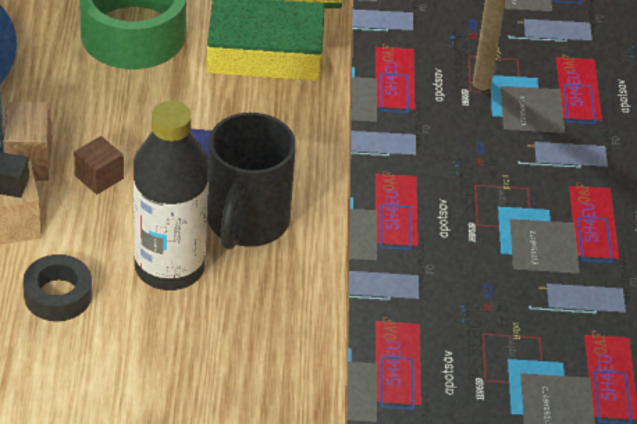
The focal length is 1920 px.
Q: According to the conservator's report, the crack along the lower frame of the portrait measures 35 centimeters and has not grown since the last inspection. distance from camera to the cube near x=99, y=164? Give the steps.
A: Actual size ≈ 4.2 cm
Edge pixels: (78, 177), (120, 152)
Apparent size = √((120 − 78)² + (177 − 152)²) = 49 px
Depth = focal length × actual size / apparent size = 1920 × 4.2 / 49 = 164.6 cm
